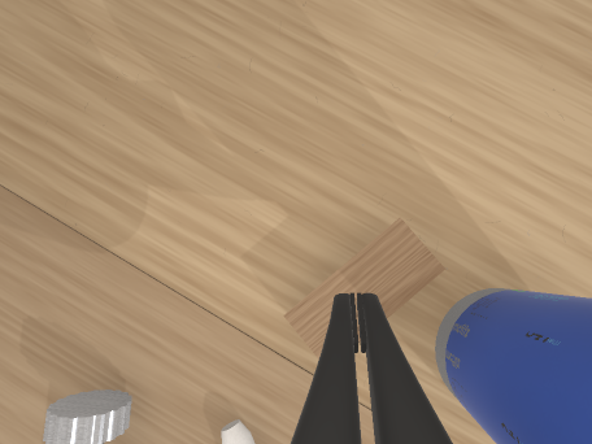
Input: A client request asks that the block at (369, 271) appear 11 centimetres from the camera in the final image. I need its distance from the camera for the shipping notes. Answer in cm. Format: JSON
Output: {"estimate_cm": 12.7}
